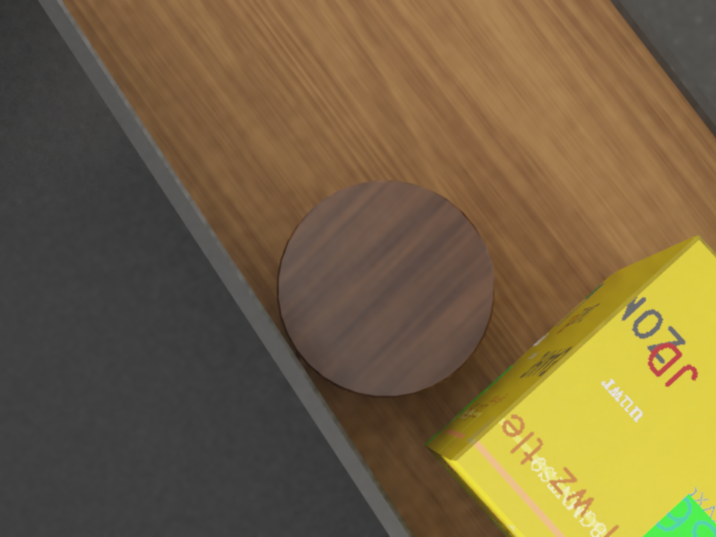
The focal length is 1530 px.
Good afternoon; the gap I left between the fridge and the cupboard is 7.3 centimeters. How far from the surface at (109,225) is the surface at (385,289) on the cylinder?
7.6 centimeters
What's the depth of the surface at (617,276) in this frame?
35.9 centimeters
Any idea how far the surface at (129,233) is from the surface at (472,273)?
8.8 centimeters
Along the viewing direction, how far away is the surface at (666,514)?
28.6 centimeters
